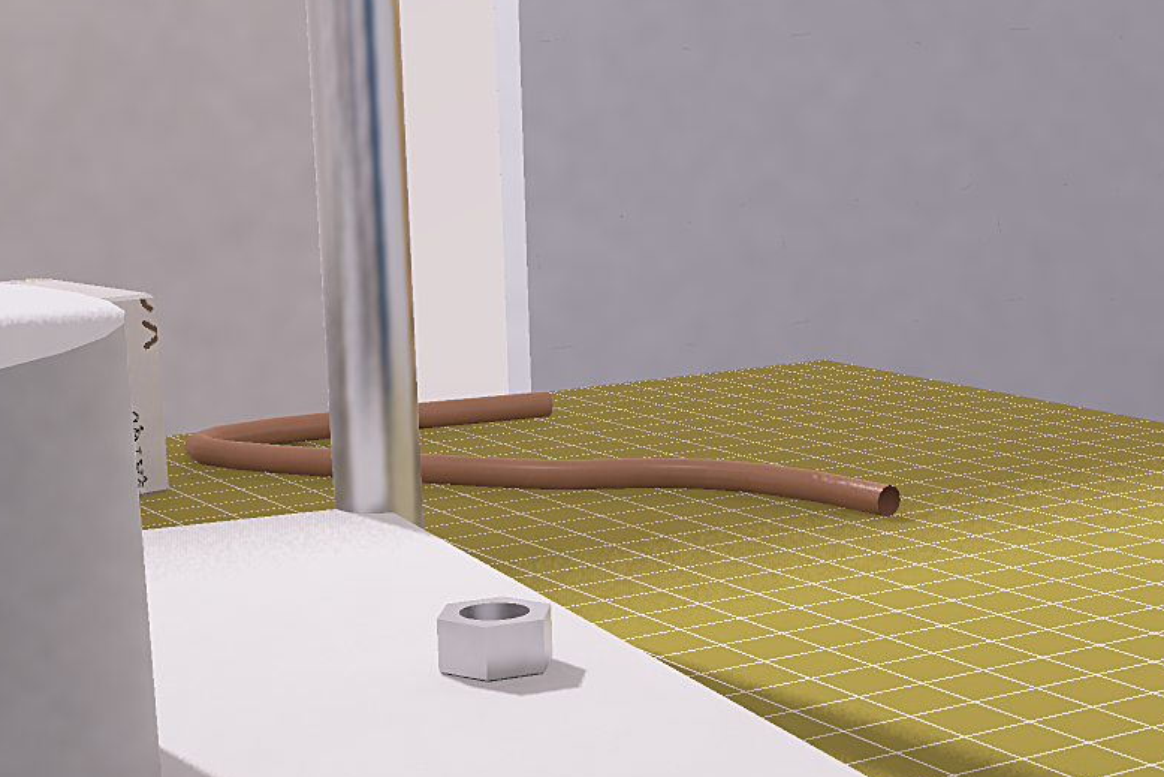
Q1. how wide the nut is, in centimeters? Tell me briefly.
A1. Probably around 1.4cm.

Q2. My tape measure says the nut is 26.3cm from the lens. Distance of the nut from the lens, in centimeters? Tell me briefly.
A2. I'll go with the given 26.3cm.

